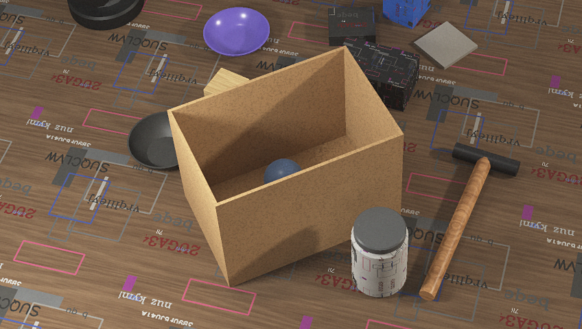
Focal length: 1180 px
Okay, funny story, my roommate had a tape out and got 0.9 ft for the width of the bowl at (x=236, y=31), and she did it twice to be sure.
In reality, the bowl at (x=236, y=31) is 0.9 ft wide.
